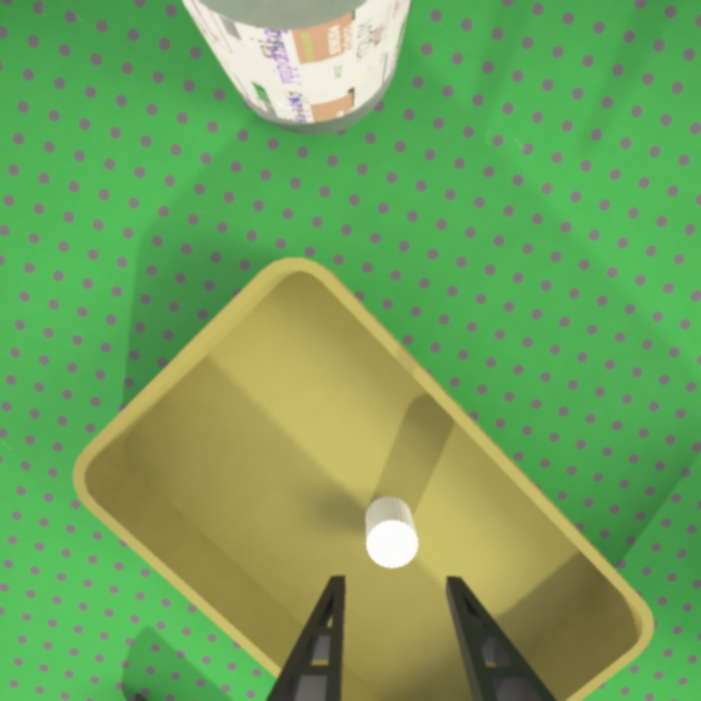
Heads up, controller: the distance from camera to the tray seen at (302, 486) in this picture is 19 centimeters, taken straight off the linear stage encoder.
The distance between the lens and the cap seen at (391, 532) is 17 centimeters.
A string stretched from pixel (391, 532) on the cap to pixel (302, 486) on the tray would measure 4 centimeters.
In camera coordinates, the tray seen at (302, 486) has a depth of 19 centimeters.
